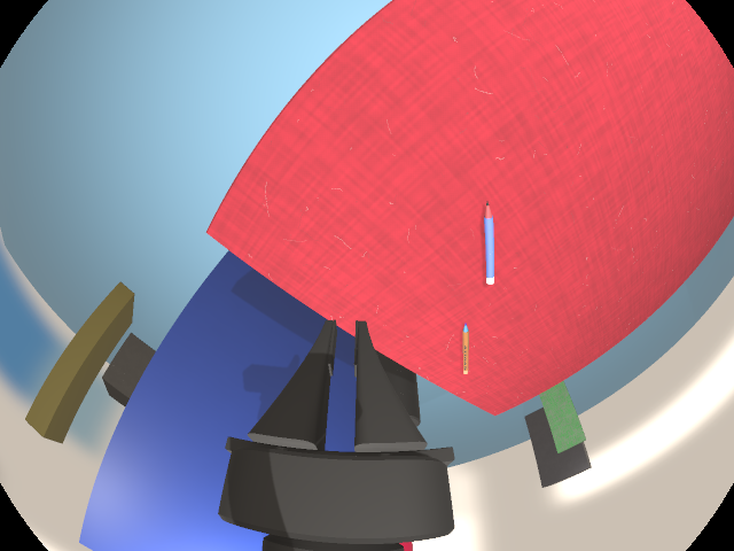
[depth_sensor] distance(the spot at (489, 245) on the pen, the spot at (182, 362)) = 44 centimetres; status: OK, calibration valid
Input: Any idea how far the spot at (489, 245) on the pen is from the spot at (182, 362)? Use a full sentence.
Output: In the real scene, the spot at (489, 245) on the pen and the spot at (182, 362) are separated by 44 centimetres, point to point.
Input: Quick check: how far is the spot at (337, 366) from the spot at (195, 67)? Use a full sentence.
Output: The vector from the spot at (337, 366) to the spot at (195, 67) has a length of 105.7 centimetres.
